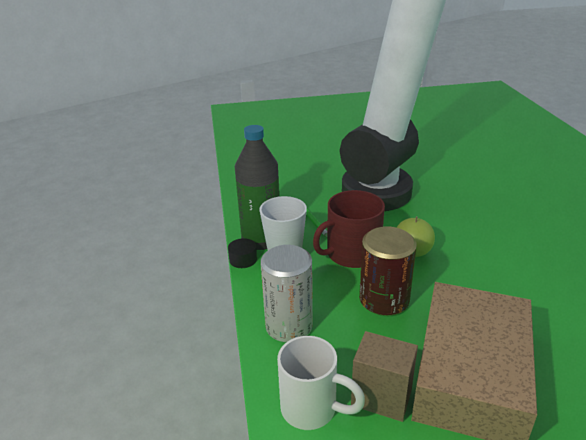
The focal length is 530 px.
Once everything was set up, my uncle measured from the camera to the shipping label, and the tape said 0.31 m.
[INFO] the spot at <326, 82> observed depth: 3.6 m.
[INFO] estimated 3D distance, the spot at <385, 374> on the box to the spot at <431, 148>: 0.73 m.
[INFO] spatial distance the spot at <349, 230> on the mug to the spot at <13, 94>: 2.98 m.
